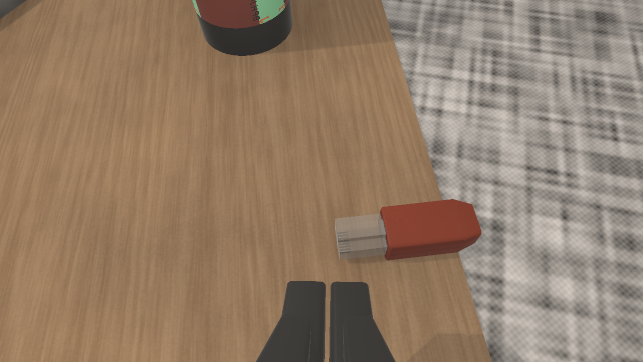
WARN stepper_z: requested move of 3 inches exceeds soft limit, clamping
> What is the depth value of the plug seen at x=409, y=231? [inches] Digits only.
5
